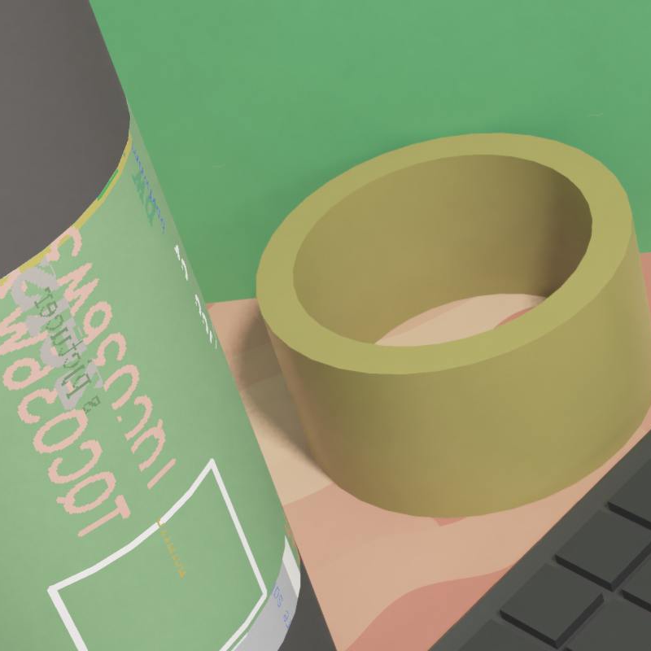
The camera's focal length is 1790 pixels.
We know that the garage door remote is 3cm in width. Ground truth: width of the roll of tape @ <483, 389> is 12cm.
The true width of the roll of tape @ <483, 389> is 12cm.
